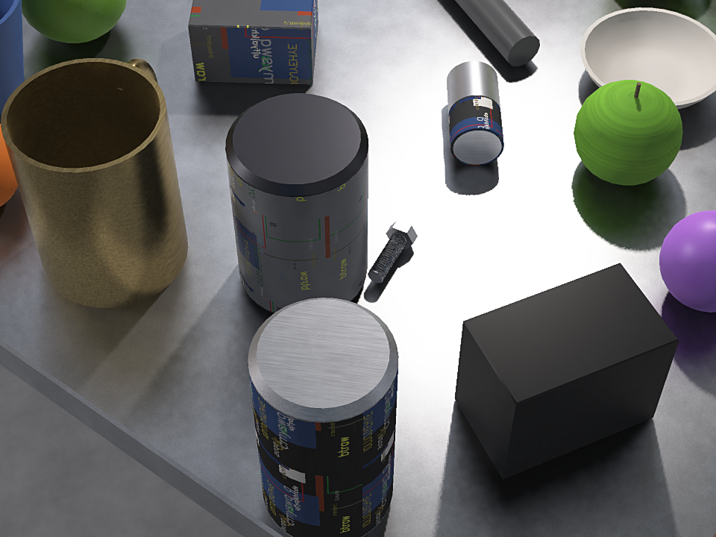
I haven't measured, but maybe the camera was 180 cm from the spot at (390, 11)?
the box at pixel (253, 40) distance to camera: 80.7 cm
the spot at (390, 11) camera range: 88.3 cm
